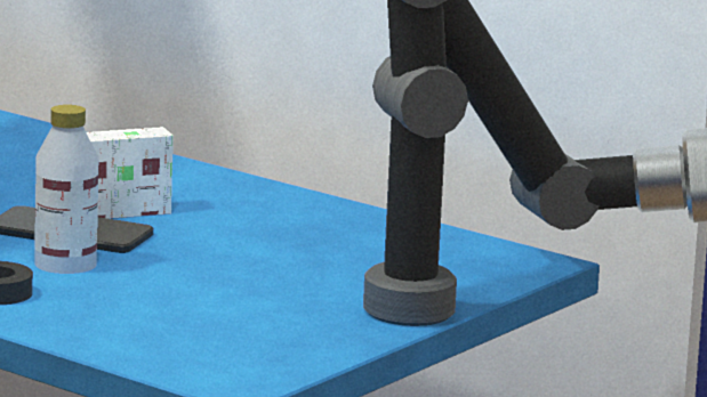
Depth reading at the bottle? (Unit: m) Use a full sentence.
Along the camera's viewing axis, the bottle is 2.68 meters out.
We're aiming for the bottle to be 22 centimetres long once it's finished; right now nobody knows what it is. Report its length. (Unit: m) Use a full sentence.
The longest visible dimension of the bottle is 0.15 meters.
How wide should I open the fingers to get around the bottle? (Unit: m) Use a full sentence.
The span of the bottle from edge to edge is 0.05 meters.
